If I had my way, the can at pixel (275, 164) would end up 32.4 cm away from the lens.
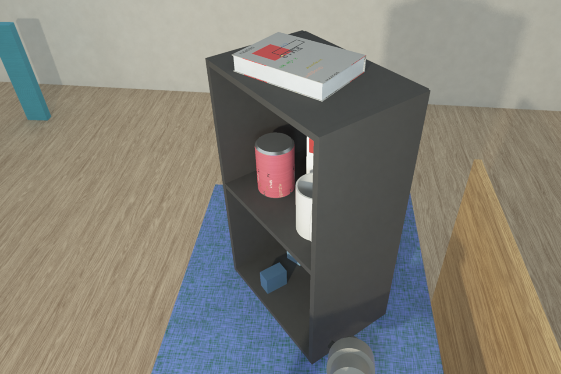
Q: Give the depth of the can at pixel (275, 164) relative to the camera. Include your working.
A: Physical size ≈ 7.1 cm
Edge pixels: (256, 165), (294, 165)
Apparent size = 294 − 256 = 38 px
Focal length ≈ 450 px
Depth = focal length × physical size ÷ apparent size = 450 × 7.1 ÷ 38 = 84.1 cm
